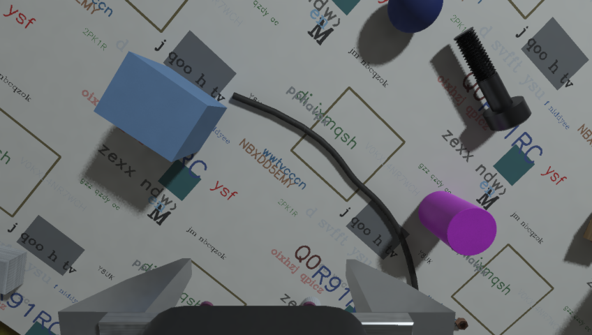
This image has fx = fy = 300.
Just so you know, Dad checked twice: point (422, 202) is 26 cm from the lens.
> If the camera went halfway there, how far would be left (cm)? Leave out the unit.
13
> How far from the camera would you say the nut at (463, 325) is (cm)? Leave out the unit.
28.3
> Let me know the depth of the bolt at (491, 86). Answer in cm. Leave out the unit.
22.6
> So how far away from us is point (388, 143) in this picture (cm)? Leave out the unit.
25.3
